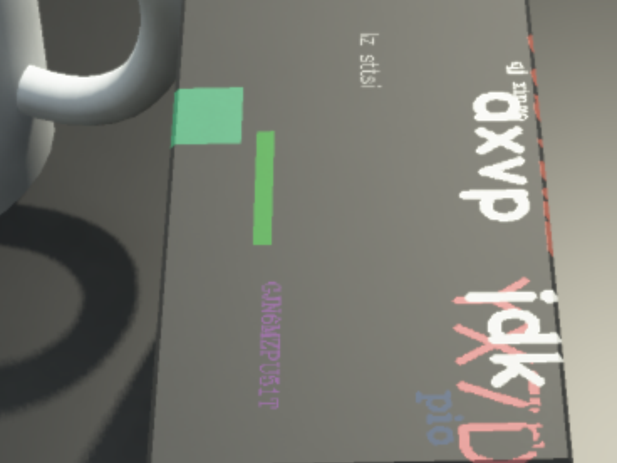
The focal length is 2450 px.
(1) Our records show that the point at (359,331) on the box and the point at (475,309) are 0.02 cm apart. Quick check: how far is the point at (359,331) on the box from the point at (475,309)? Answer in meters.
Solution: That 0.02 cm doesn't fit this picture. I'd estimate 0.02 metres.
